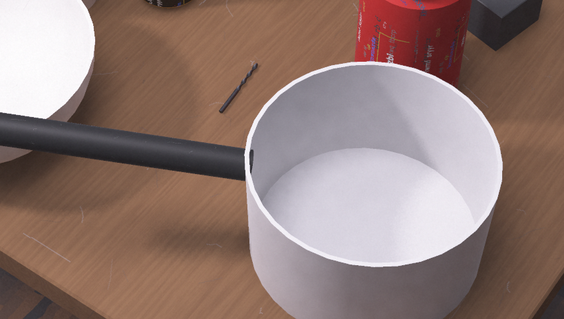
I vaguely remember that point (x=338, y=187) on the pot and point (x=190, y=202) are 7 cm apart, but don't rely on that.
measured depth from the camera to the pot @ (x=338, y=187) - 106 cm
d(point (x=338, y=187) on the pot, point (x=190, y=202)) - 11 cm
